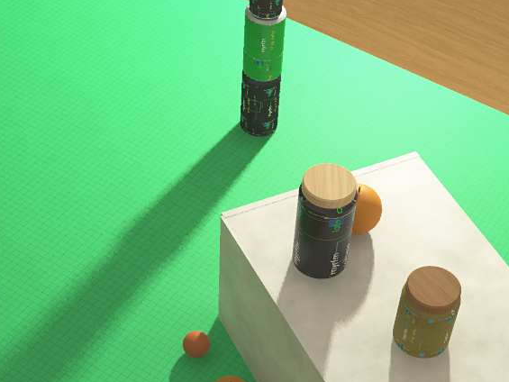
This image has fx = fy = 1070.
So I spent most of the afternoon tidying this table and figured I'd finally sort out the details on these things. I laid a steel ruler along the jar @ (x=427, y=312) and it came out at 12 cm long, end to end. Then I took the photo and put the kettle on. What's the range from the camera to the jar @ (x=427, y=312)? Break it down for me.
Physical span = 12.0 cm (given)
Endpoints: (416, 357), (438, 267)
Span in the image = sqrt((438 - 416)^2 + (357 - 267)^2) = 93 px
Distance = focal length * physical span / span in the image = 1070 * 12.0 / 93 = 138.1 cm
